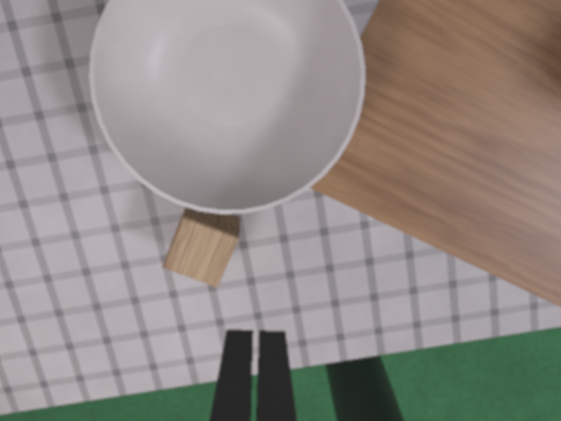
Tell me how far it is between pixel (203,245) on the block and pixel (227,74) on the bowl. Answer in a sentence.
Measured point to point, pixel (203,245) on the block and pixel (227,74) on the bowl are 12.9 cm apart.
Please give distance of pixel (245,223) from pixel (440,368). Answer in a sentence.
Measured in 3D, the distance from pixel (245,223) to pixel (440,368) is 92.6 cm.
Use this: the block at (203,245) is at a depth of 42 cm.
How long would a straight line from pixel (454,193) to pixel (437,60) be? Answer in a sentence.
The 3D distance between pixel (454,193) and pixel (437,60) comes to 10.8 cm.
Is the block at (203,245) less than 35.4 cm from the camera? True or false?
false
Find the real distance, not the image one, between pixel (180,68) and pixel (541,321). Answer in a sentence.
The vector from pixel (180,68) to pixel (541,321) has a length of 37.6 cm.
